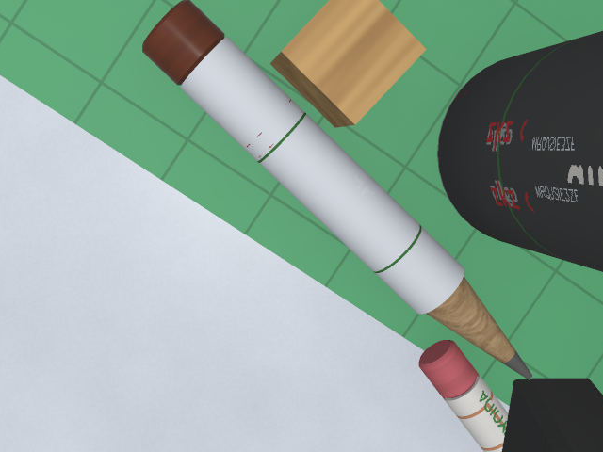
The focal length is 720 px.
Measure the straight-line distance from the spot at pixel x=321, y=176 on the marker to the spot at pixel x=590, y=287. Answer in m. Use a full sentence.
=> Measured point to point, the spot at pixel x=321, y=176 on the marker and the spot at pixel x=590, y=287 are 0.092m apart.
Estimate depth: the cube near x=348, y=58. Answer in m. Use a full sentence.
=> The z-distance from the camera to the cube near x=348, y=58 is 0.176m.
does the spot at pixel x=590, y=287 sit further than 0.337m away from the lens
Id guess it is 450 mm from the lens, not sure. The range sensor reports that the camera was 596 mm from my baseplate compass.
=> no
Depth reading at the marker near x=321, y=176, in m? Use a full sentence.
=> The scene depth at the marker near x=321, y=176 is 0.185m.
